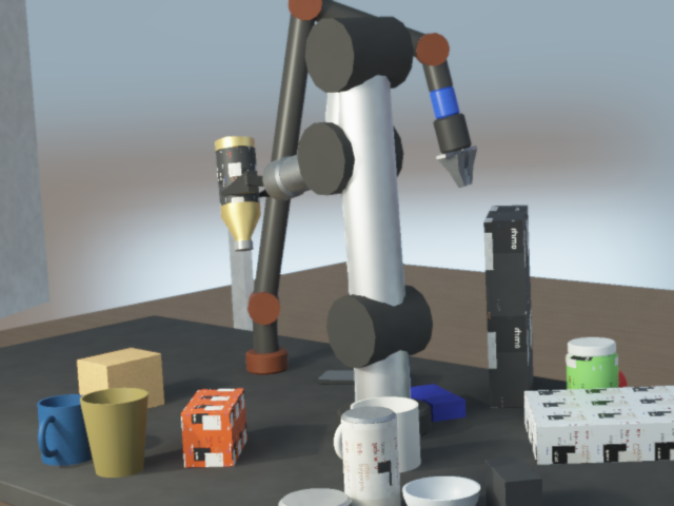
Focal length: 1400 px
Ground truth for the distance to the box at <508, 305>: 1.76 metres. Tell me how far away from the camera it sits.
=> 1.76 metres
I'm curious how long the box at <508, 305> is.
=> ~0.27 metres
